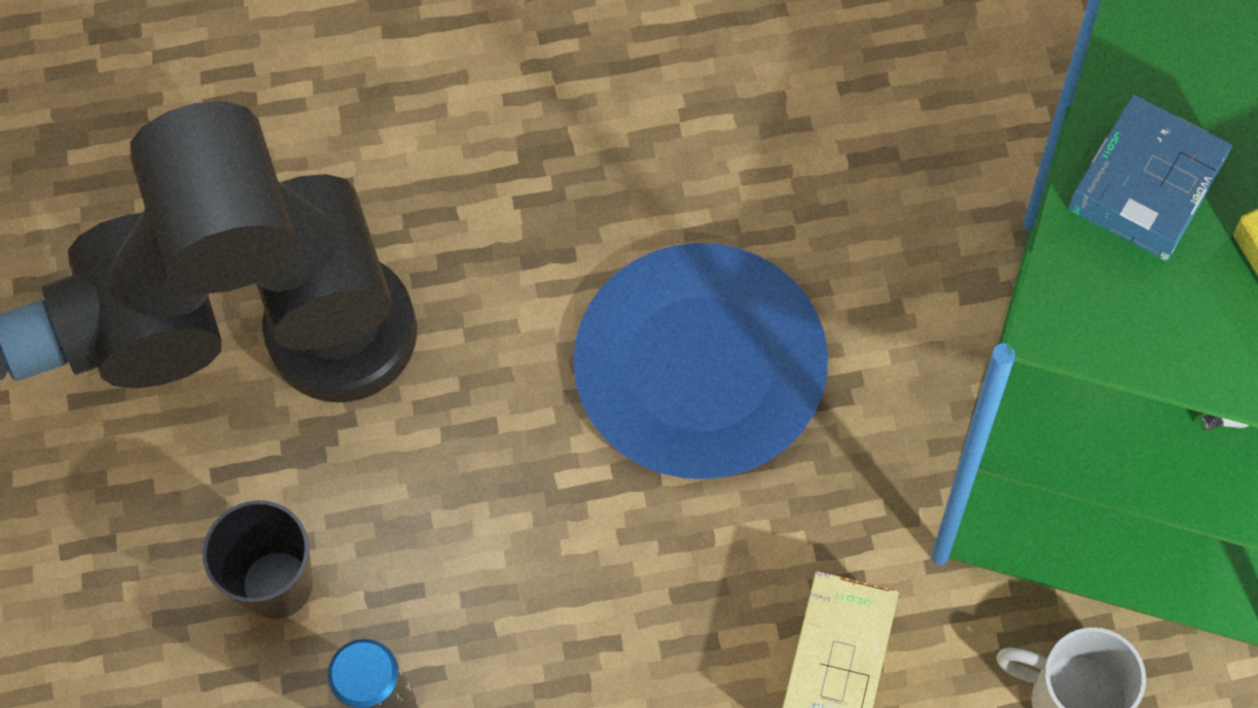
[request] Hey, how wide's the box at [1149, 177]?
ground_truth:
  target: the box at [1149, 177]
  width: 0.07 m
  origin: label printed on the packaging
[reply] 0.07 m
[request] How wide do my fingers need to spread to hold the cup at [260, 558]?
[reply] 0.09 m
